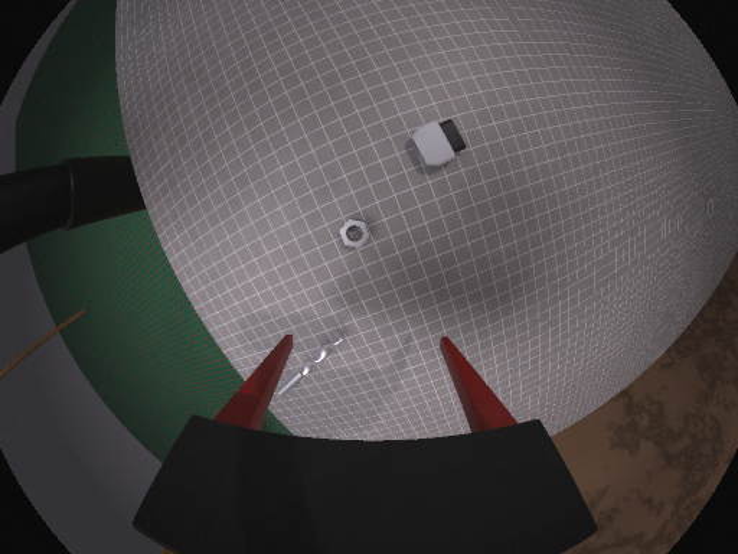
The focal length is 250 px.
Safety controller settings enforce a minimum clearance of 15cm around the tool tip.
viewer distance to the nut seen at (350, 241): 15cm
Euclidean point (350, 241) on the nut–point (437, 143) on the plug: 8cm
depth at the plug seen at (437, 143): 13cm
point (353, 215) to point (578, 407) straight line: 37cm
